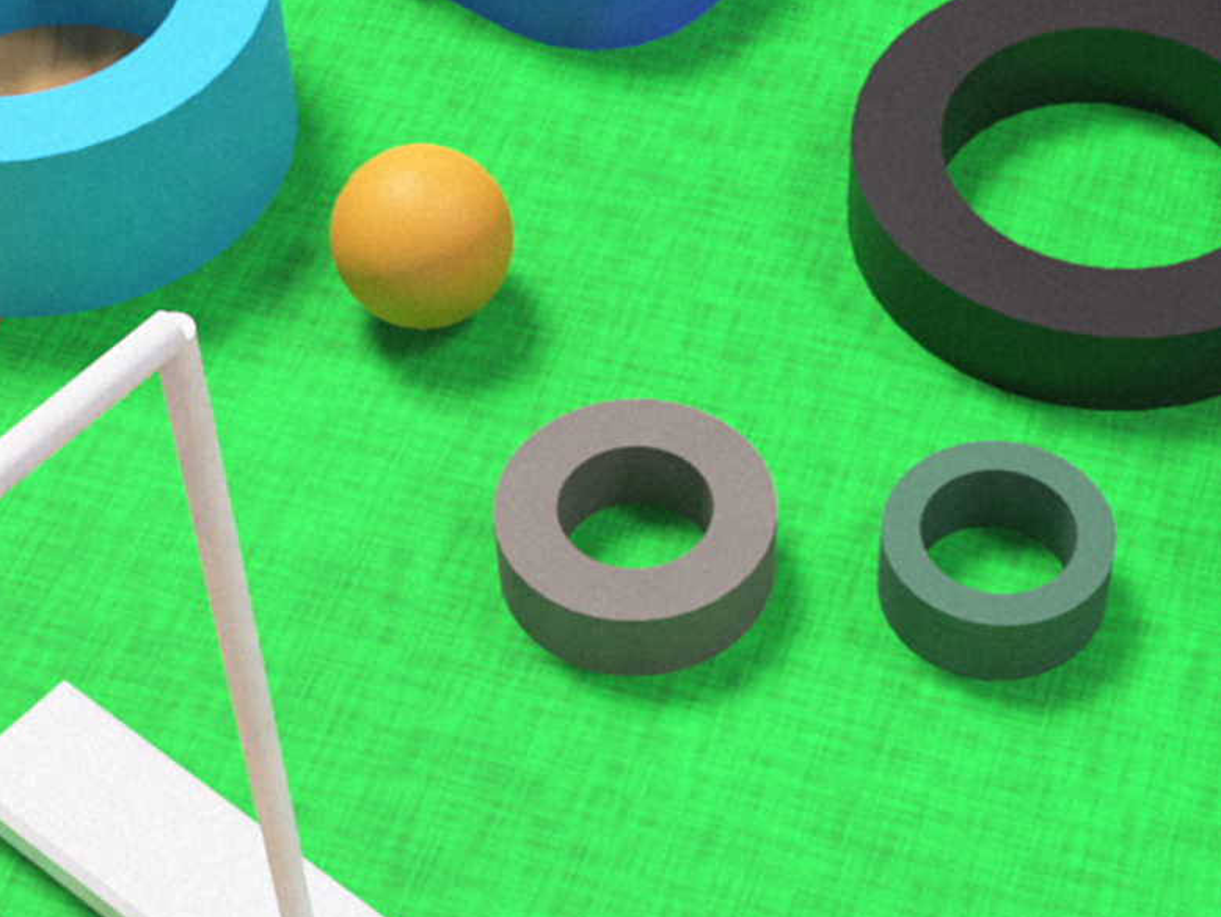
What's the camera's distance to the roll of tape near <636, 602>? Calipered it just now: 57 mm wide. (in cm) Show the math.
Real size = 5.7 cm, as given
Opposite edges: (495, 537), (776, 537)
Size in the image = 776 − 495 = 281 px
Focal length ≈ 2960 px
Depth = focal length × real size ÷ size in the image = 2960 × 5.7 ÷ 281 = 60.0 cm
